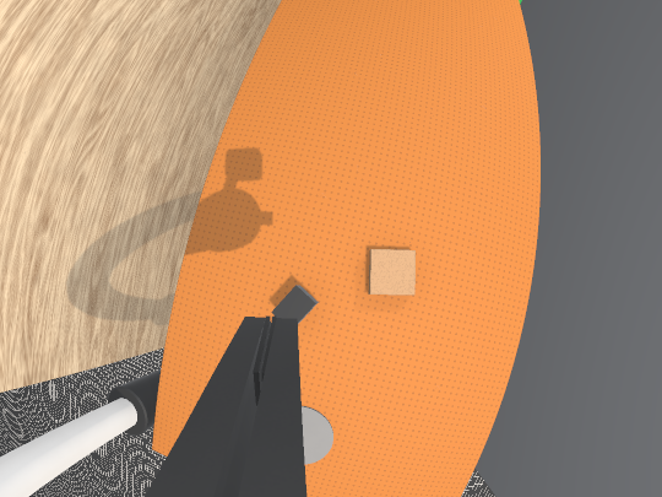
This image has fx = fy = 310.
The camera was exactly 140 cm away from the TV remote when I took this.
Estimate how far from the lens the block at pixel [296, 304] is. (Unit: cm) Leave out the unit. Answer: 37.4
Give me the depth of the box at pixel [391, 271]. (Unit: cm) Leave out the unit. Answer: 39.8
